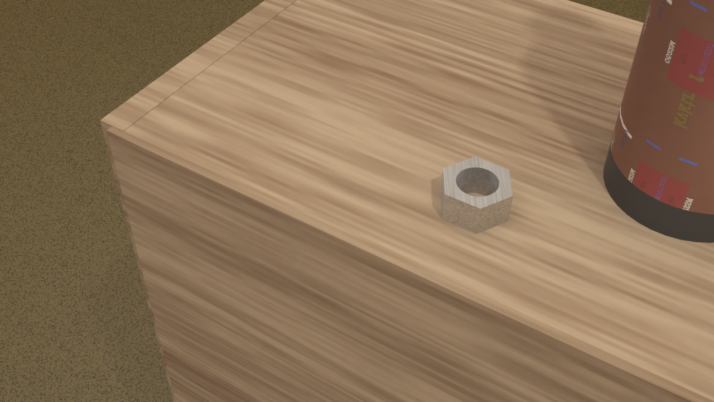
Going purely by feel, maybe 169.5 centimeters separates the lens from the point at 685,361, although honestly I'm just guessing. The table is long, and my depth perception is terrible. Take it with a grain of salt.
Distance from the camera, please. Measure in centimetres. 27.7 centimeters.
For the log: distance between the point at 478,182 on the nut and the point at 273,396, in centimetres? 17.1 centimeters.
